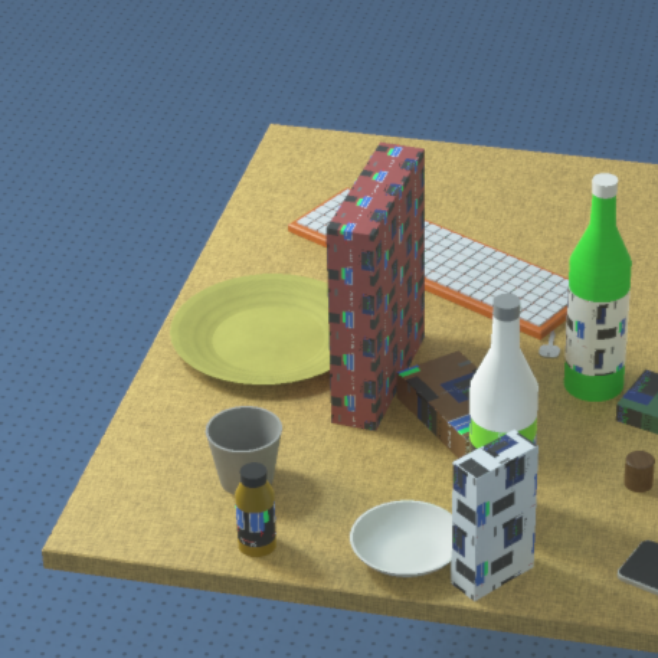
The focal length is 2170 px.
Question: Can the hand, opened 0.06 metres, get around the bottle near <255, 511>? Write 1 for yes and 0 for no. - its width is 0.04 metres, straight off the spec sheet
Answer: 1

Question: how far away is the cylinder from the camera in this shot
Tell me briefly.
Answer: 2.44 metres.

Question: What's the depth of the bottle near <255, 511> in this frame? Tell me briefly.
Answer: 2.32 metres from the camera.

